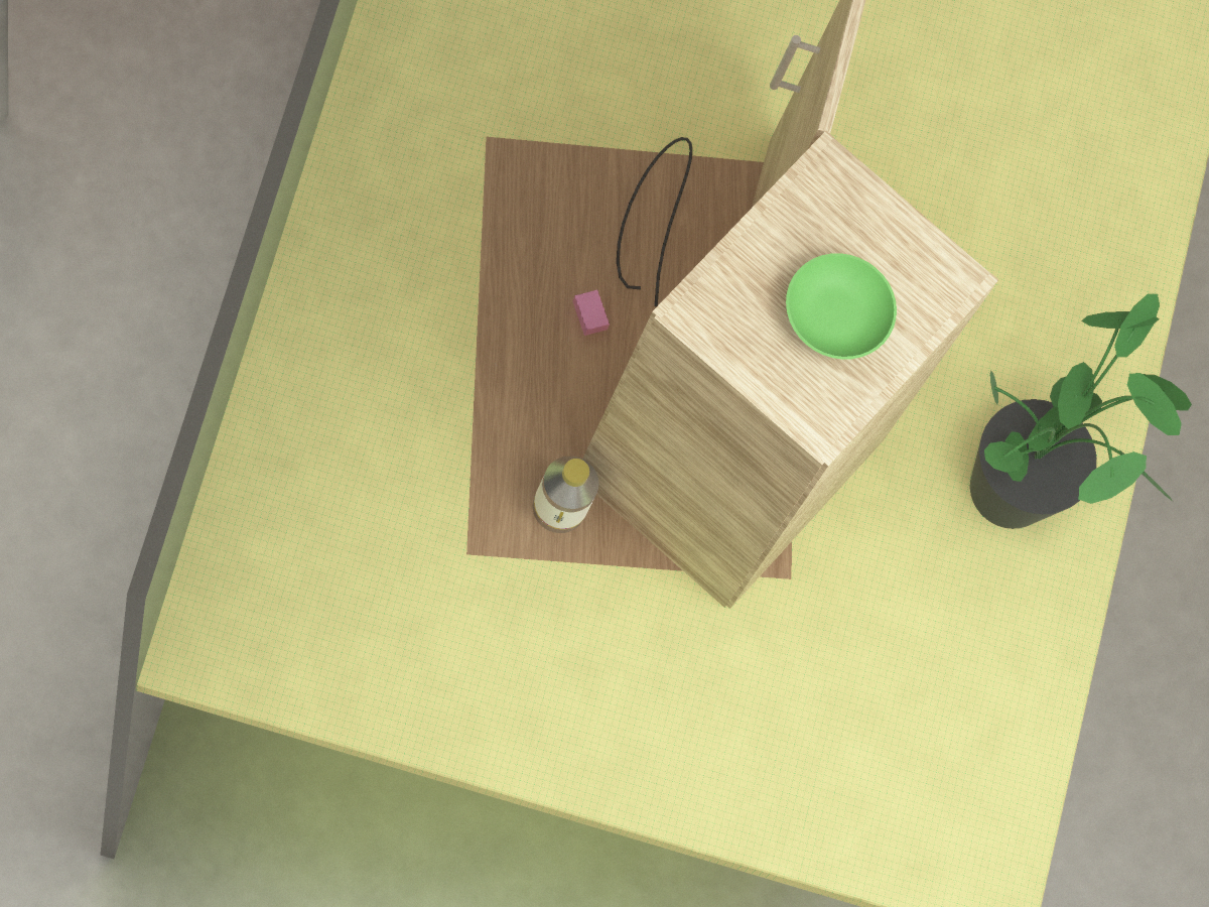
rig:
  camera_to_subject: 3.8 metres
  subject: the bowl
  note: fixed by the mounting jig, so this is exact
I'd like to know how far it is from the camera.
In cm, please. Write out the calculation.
Distance from the camera = 380.0 cm (given)
Answer: 380.0 cm
